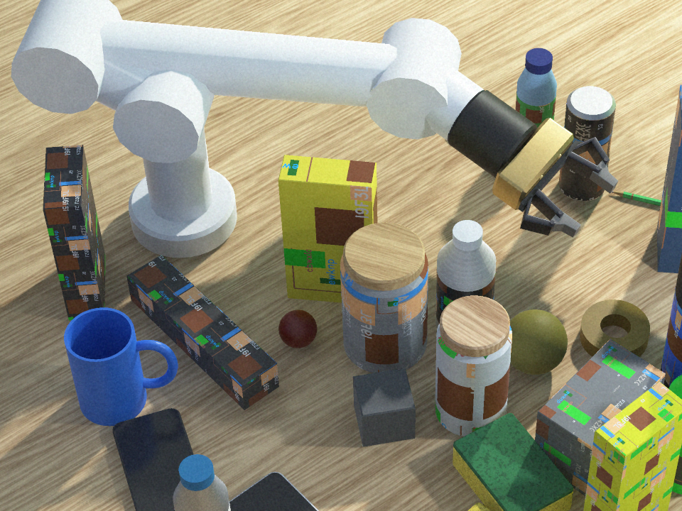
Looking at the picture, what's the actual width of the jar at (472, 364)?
My estimate is 0.07 meters.
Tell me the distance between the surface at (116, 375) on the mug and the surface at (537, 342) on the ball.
I get 0.41 meters.
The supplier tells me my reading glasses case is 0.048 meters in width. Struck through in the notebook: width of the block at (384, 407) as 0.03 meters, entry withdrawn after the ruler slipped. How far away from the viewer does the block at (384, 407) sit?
Close to 1.64 meters.
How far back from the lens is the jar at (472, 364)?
It's about 1.59 meters away.
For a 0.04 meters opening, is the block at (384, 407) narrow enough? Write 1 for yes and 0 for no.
0
